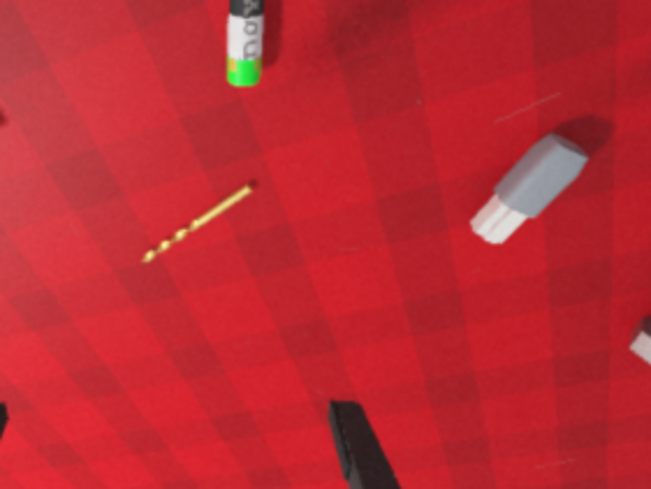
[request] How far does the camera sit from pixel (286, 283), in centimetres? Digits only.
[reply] 25.1
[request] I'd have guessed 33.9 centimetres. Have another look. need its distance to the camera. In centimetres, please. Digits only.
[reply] 25.1
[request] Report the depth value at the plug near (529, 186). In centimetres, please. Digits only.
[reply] 21.6
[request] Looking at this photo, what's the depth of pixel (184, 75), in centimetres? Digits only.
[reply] 18.6
